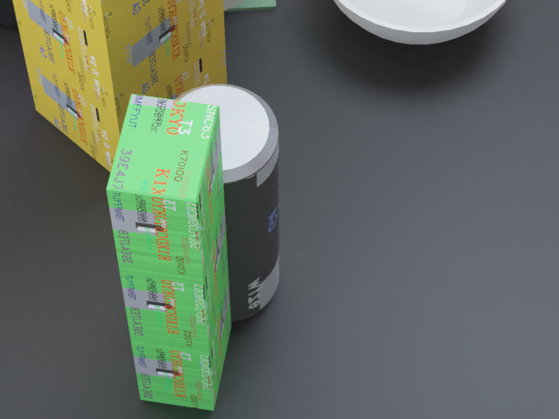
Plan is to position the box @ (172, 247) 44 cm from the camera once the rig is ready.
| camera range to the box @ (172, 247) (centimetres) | 69.5 |
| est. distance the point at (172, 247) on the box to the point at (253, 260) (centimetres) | 11.1 |
